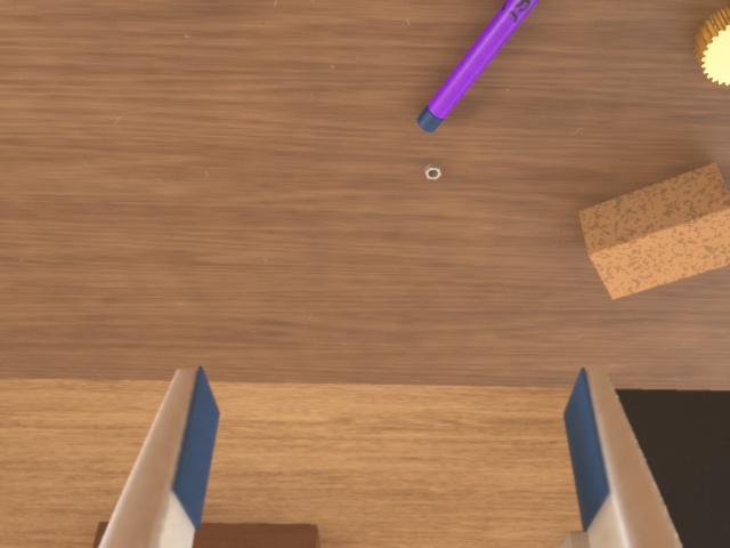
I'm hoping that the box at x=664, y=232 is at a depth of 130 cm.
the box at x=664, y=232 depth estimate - 45 cm
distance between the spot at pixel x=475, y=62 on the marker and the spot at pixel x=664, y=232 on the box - 17 cm
